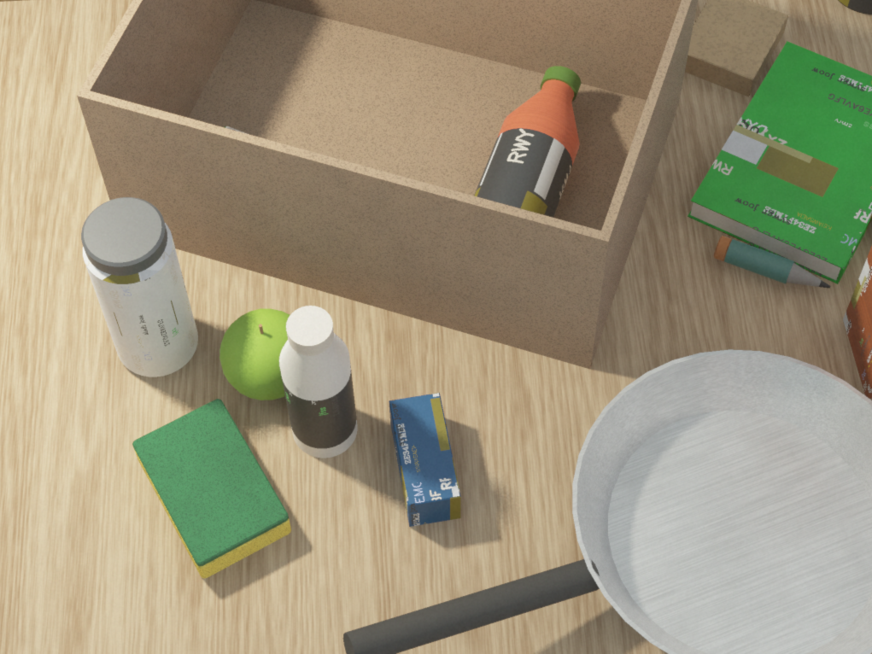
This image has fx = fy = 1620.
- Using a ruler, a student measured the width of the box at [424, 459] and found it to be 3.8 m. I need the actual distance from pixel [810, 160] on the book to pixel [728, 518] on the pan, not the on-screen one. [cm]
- 30.6 cm
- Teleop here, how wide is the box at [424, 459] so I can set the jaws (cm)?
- It looks closer to 3.8 cm, so I'd double-check that 3.8 m.
